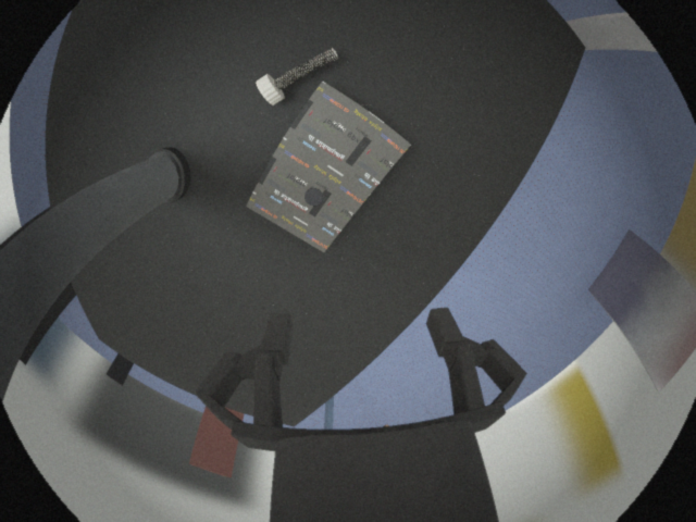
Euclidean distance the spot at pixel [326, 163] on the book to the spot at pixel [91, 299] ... 94.8 cm
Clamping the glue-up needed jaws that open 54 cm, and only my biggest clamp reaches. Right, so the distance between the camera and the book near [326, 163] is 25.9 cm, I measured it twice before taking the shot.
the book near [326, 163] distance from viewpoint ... 25.9 cm
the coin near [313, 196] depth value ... 28 cm
